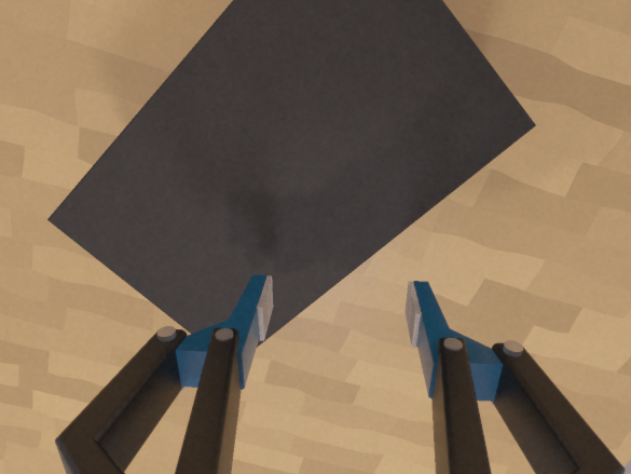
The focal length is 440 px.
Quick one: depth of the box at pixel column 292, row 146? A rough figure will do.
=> The box at pixel column 292, row 146 is at a depth of 6 inches.
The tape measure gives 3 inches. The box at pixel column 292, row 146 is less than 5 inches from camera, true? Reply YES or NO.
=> YES
